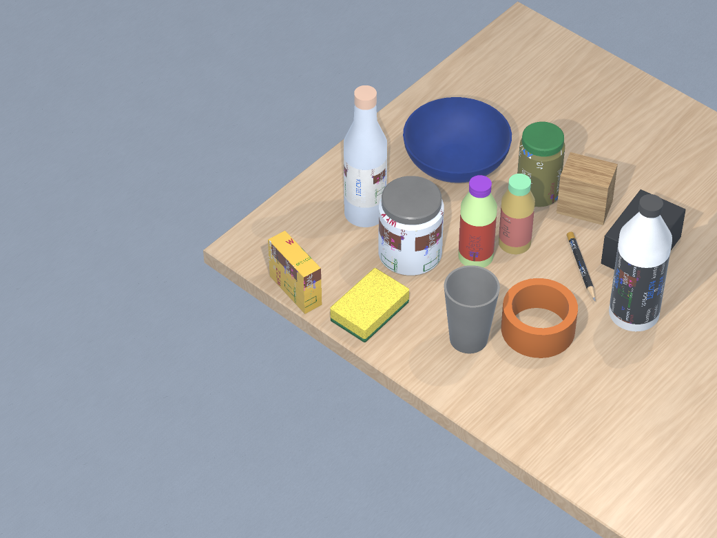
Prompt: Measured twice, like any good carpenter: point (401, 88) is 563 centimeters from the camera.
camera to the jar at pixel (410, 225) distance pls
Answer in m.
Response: 3.63m

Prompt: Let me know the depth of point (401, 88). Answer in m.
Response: 5.63m

